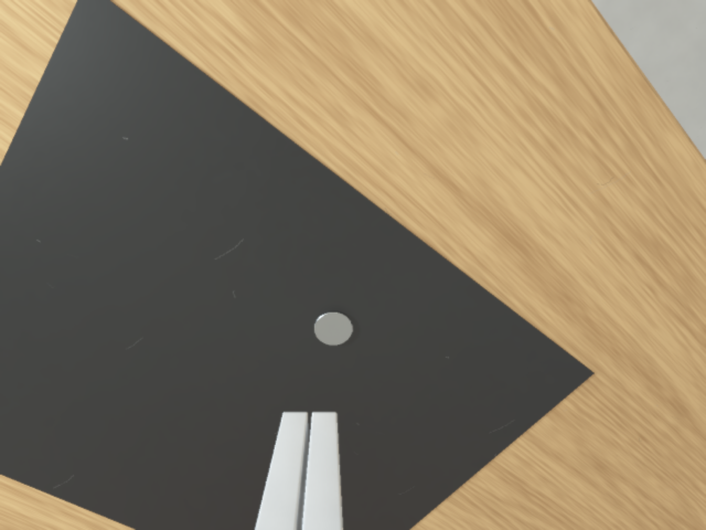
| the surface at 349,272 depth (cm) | 18.8 |
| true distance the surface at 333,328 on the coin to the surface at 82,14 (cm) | 15.4 |
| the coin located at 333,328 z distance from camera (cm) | 19.7 |
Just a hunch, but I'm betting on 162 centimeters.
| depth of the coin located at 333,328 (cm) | 19.7 |
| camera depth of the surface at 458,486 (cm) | 24.6 |
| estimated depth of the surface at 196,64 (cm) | 15.4 |
